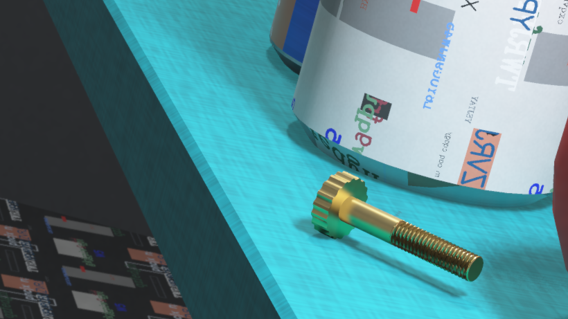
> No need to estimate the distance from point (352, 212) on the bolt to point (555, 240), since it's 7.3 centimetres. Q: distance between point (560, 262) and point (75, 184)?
299.5 centimetres
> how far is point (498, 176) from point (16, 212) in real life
It comes to 294.6 centimetres.
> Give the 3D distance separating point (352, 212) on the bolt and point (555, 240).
Straight line: 7.3 centimetres.
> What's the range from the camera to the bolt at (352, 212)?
It's 52.5 centimetres away.
